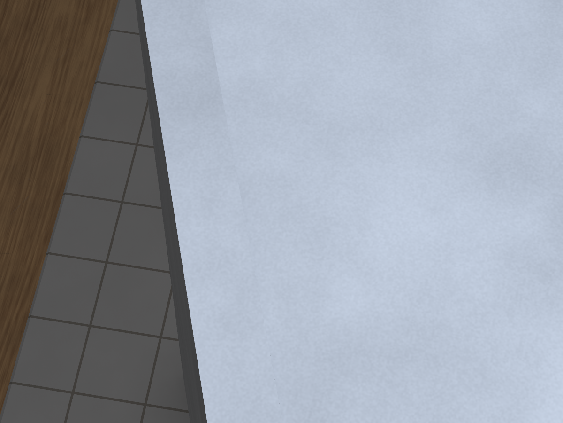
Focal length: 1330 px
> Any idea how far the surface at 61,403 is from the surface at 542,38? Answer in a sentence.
I'd say 47.9 centimeters.
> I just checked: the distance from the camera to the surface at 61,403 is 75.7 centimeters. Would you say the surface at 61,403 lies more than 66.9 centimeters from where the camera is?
yes
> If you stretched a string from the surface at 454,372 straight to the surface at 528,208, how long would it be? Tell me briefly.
4.7 centimeters
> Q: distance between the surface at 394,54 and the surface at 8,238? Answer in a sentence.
It comes to 139.3 centimeters.
